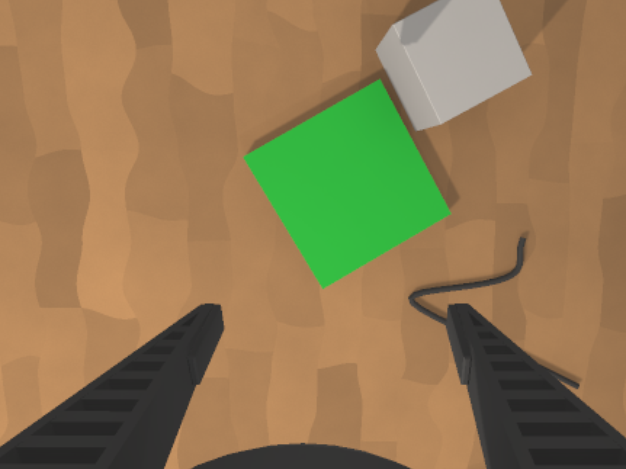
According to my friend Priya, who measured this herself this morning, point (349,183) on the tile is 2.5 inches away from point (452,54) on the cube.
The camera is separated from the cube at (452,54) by 6.2 inches.
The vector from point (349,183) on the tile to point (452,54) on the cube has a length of 2.5 inches.
